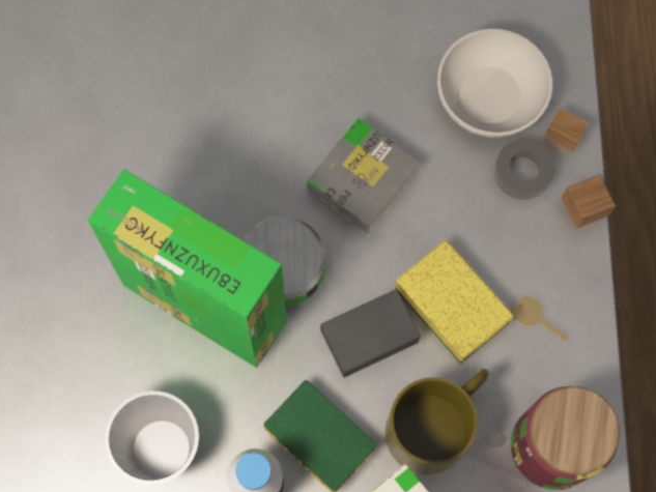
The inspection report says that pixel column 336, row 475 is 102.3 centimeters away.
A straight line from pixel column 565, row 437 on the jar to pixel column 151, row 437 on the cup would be 33.1 centimeters long.
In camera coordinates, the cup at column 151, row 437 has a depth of 105.1 centimeters.
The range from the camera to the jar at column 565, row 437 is 96.1 centimeters.
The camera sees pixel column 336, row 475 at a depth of 102.3 centimeters.
